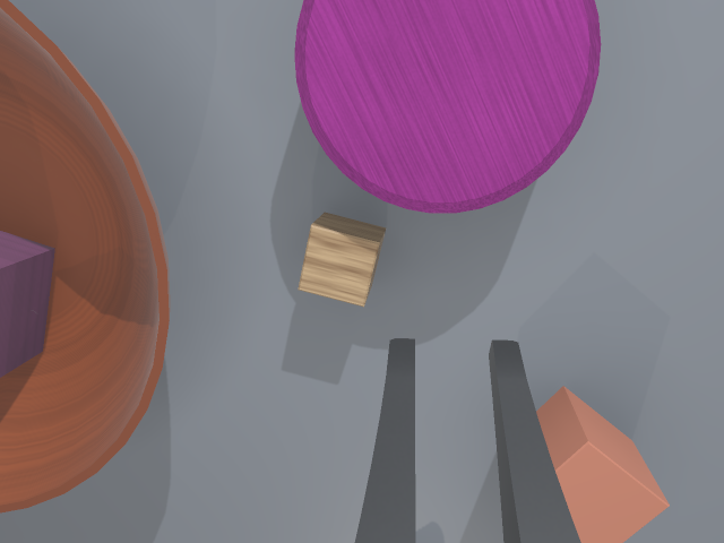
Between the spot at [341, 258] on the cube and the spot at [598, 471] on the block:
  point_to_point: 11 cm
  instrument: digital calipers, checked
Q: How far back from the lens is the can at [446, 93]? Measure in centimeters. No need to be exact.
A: 15
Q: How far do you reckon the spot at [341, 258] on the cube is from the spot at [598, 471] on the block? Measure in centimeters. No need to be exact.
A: 11
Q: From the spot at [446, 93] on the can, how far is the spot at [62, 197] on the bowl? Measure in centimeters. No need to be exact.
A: 15
